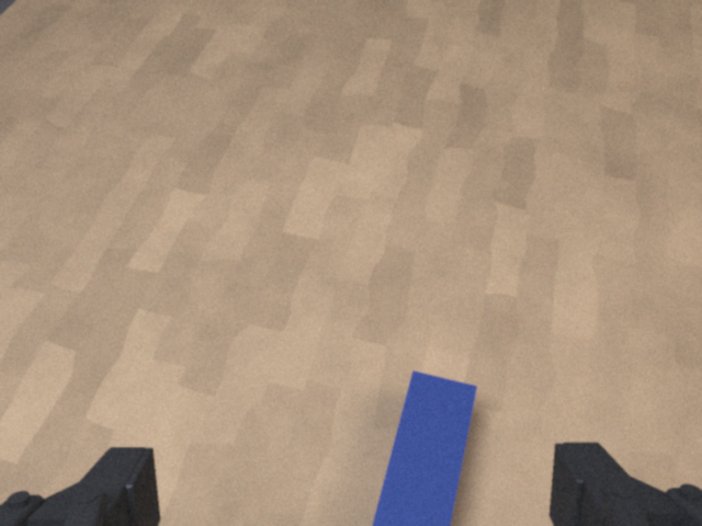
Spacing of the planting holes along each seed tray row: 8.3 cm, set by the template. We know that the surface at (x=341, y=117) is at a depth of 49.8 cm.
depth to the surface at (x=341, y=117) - 49.8 cm.
